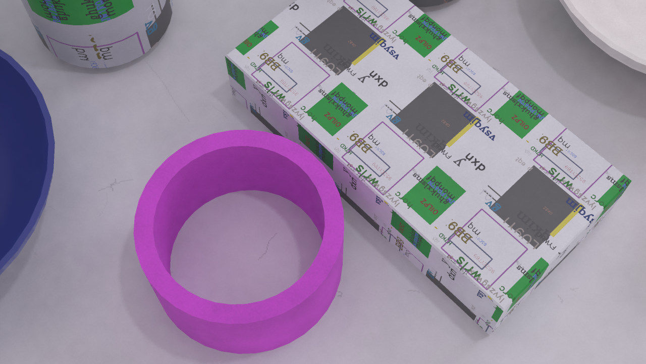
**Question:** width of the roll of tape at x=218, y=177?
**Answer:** Approx. 9.1 cm

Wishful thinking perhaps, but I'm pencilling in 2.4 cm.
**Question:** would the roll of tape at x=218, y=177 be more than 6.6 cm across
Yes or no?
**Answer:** Yes

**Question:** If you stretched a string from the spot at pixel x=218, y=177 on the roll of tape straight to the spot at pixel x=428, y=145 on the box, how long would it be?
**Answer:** Approx. 10.2 cm

